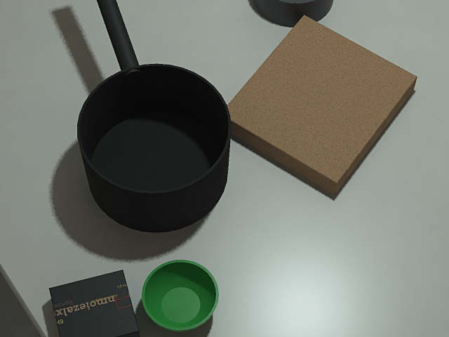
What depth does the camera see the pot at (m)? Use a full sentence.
In camera coordinates, the pot has a depth of 1.33 metres.
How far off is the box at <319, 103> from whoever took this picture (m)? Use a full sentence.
Seen from the camera, the box at <319, 103> lies at a depth of 1.33 metres.
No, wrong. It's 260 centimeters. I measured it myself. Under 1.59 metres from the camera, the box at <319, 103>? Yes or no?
No.
